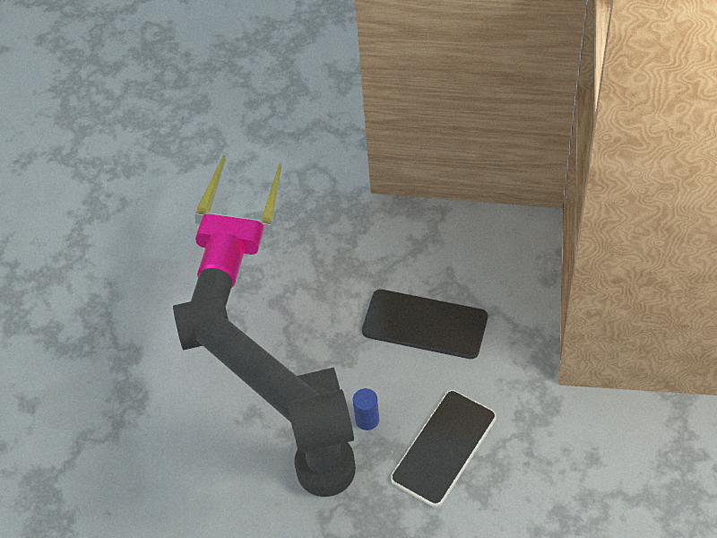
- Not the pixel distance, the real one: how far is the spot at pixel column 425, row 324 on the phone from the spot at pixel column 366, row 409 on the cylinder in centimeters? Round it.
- Roughly 17 cm.
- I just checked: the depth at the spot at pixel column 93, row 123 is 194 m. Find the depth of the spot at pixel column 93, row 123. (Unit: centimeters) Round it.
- 194 m can't be right. It looks like about 194 cm.
